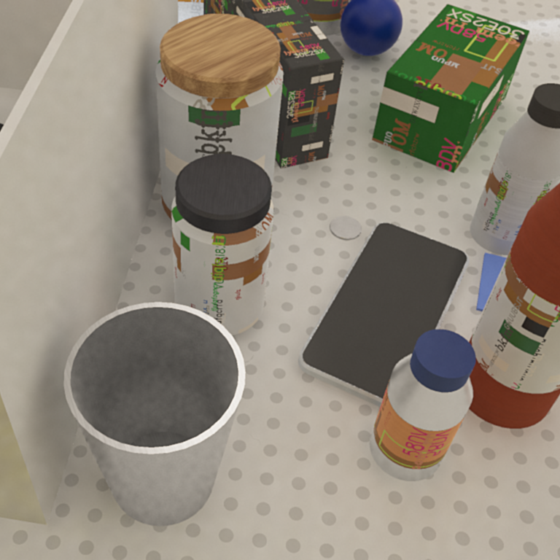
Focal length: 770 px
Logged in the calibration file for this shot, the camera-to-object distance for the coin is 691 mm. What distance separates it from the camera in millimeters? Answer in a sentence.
The coin is at a depth of 691 mm.
